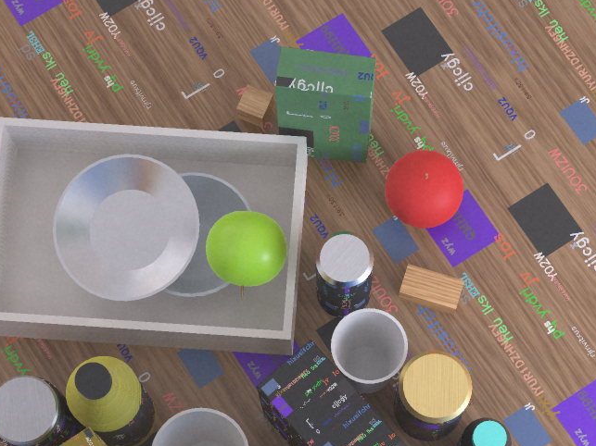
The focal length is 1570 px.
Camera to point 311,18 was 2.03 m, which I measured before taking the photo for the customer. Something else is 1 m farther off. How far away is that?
3.03 m
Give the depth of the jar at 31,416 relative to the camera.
Approximately 1.72 m
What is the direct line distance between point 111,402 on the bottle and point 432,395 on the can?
Approximately 0.35 m
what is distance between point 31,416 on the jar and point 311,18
Approximately 0.65 m
